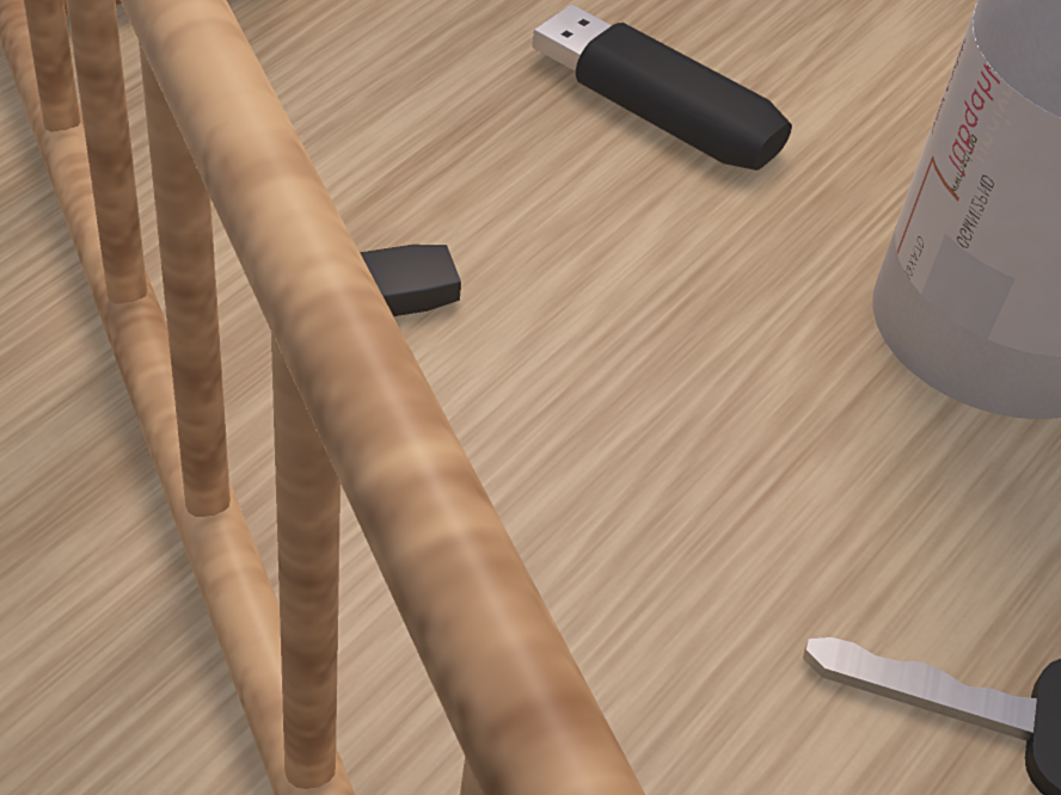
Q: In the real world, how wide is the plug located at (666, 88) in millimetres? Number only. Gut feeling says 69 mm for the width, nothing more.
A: 15
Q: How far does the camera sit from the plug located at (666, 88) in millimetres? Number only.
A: 303
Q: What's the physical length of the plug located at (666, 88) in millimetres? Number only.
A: 53
